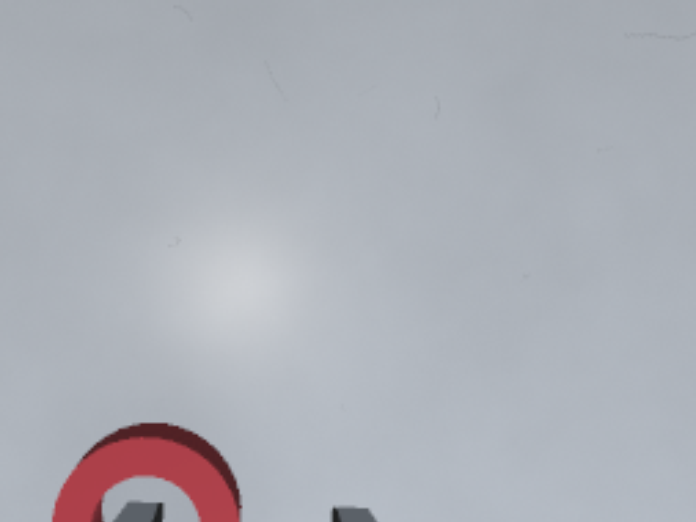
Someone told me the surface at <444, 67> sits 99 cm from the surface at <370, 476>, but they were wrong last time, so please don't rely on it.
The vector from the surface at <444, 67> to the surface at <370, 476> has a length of 13 cm.
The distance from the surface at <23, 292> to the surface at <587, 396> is 18 cm.
